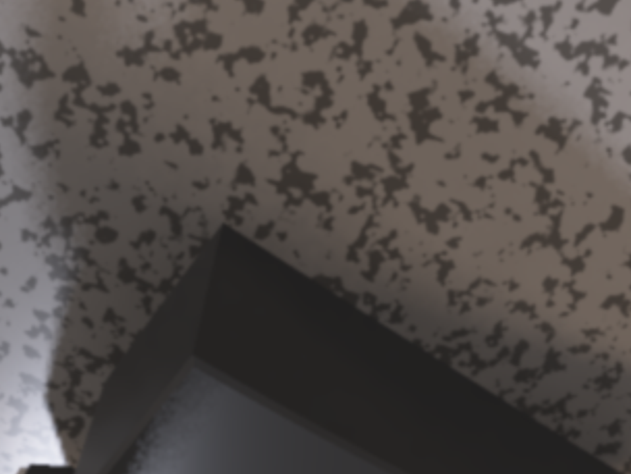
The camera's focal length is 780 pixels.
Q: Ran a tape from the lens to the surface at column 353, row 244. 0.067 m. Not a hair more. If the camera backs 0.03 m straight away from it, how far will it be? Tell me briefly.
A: That would be 0.097 m.
